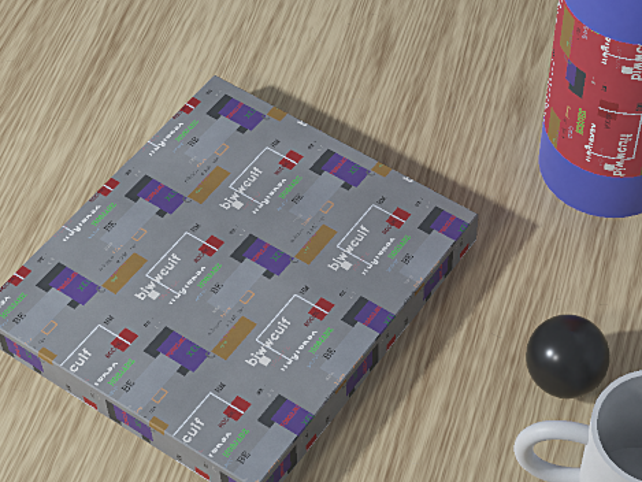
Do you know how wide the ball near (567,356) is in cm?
4.6 cm
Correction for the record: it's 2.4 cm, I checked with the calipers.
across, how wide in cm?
2.4 cm
